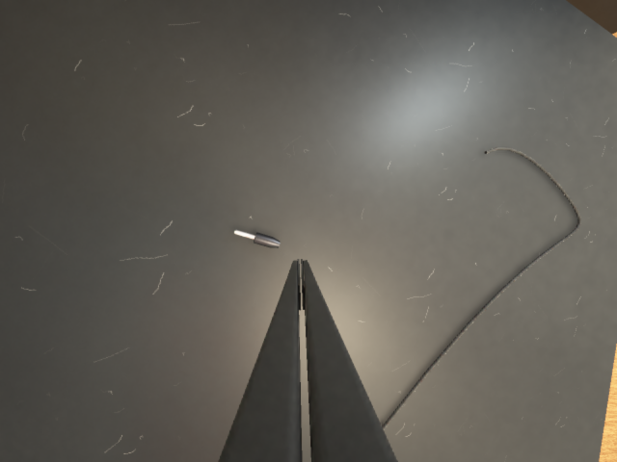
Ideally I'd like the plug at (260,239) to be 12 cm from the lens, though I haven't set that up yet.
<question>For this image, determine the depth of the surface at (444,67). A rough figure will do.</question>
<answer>Approx. 27 cm.</answer>
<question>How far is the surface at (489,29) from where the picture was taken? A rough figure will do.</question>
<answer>Approx. 28 cm.</answer>
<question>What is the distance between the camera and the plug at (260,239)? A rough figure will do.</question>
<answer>Approx. 20 cm.</answer>
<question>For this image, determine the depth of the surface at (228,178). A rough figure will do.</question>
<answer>Approx. 20 cm.</answer>
